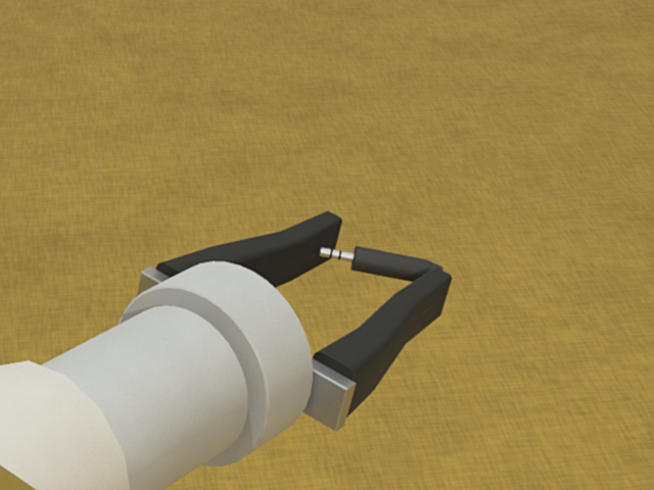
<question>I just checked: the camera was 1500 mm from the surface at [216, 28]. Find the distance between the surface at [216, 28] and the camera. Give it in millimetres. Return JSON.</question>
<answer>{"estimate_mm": 1500}</answer>
